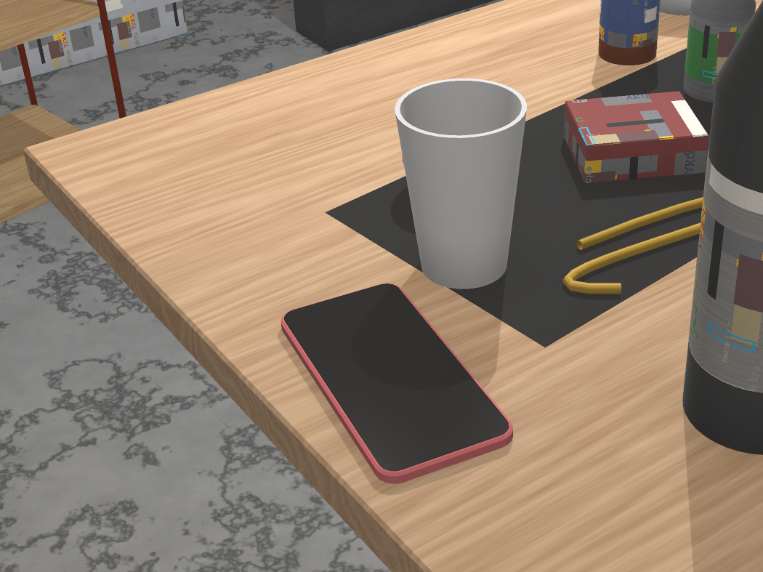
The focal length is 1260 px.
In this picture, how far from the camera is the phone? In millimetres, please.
682

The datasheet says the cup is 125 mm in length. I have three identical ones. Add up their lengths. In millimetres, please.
375

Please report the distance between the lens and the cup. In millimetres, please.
714

